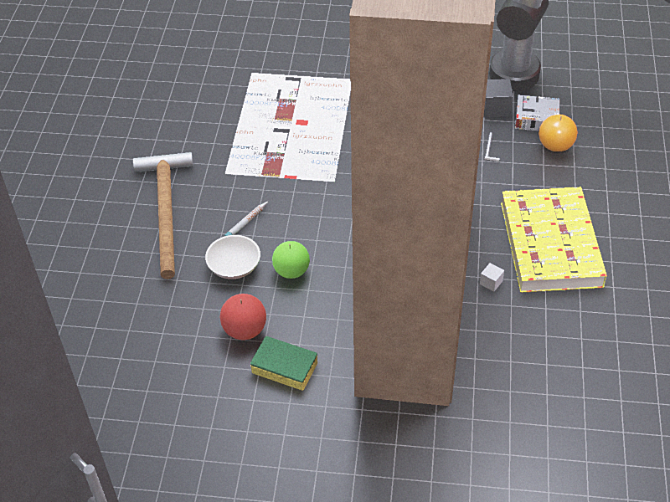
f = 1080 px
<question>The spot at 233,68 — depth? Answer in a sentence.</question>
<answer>Its depth is about 2.27 meters.</answer>
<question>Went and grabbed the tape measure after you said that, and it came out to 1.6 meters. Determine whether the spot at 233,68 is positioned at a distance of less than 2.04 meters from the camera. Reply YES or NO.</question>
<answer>YES.</answer>
